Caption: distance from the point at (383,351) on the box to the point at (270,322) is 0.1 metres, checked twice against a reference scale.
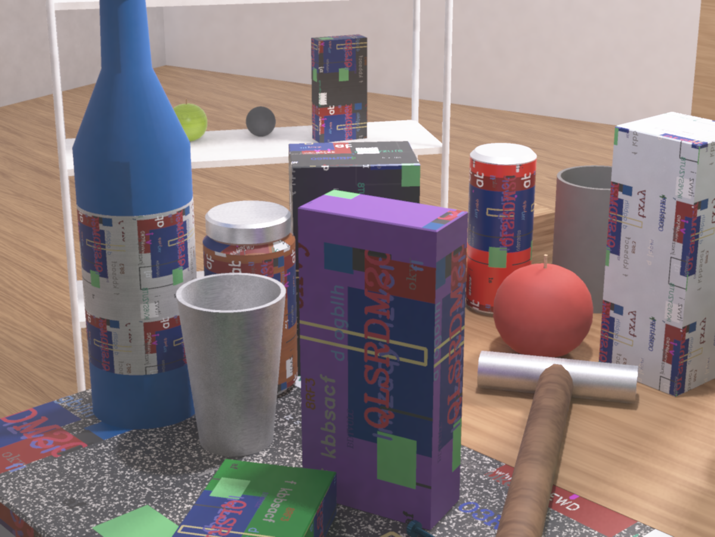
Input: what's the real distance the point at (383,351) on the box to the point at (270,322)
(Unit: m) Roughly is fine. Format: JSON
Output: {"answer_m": 0.1}
